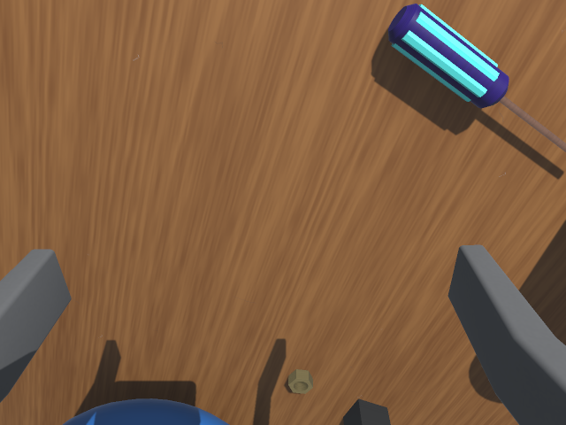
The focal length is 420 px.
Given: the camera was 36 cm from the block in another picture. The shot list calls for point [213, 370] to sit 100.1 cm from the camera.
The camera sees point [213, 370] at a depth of 31.7 cm.
